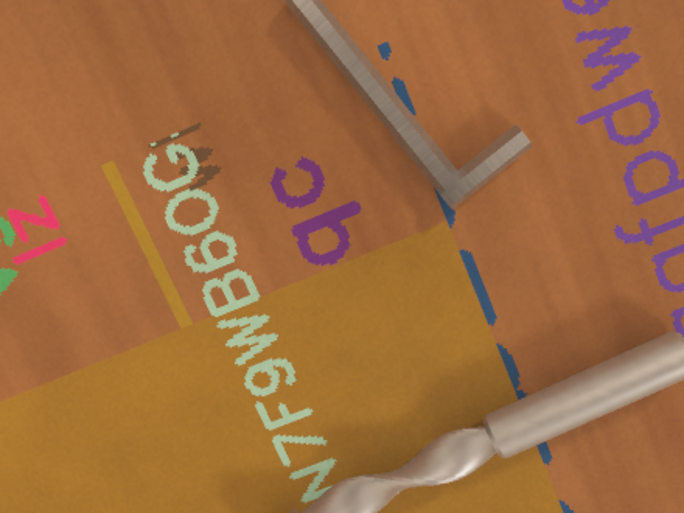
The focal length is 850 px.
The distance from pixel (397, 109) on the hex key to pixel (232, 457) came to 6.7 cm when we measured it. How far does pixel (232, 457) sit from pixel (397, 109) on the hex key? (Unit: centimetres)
6.7 cm
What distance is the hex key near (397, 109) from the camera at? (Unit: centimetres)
13.1 cm
